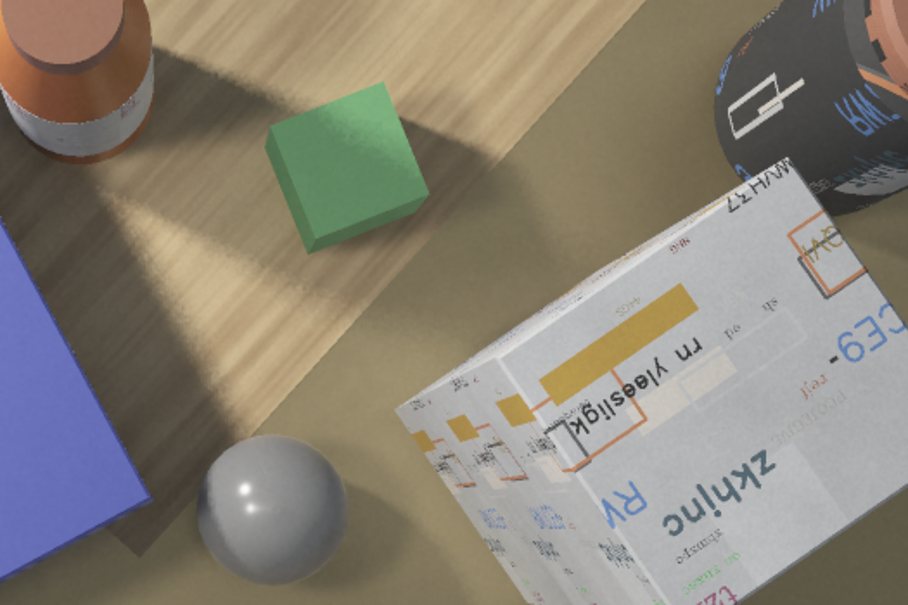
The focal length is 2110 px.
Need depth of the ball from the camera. Looks like 22.6 in.
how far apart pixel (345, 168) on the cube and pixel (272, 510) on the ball Roughly 3.9 in in a straight line.
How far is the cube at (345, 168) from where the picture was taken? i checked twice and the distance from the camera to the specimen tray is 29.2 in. Roughly 23.1 in.
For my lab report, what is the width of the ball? Close to 1.6 in.
